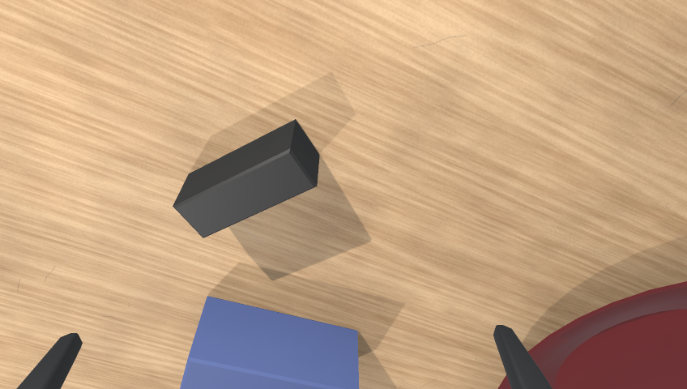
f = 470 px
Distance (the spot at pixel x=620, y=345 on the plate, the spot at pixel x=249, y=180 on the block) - 0.23 metres
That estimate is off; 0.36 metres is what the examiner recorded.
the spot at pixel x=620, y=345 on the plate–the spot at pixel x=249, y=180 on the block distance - 0.36 metres
